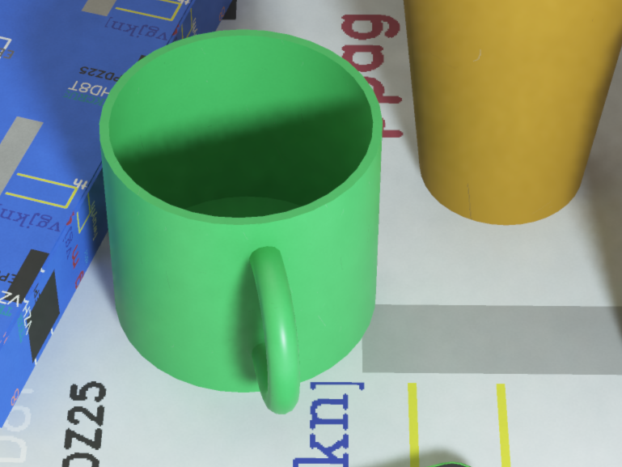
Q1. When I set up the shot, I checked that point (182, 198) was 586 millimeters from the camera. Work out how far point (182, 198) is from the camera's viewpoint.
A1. 586 millimeters

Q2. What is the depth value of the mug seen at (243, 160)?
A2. 583 millimeters

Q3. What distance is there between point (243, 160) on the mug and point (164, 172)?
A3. 23 millimeters

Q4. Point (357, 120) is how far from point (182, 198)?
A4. 65 millimeters

